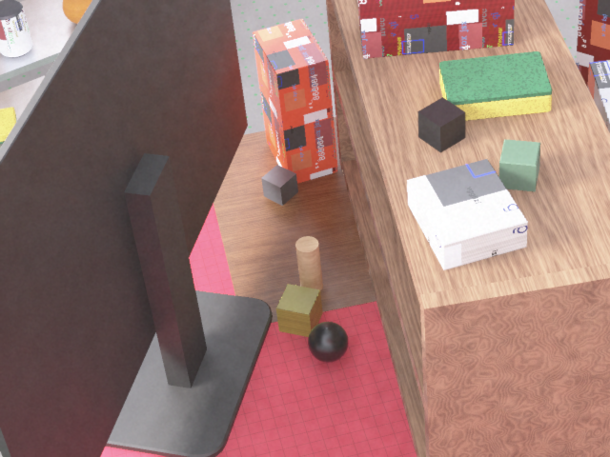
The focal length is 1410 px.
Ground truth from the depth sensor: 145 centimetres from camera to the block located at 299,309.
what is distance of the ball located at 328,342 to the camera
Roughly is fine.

141 centimetres

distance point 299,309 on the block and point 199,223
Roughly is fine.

14 centimetres

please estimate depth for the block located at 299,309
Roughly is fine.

145 centimetres

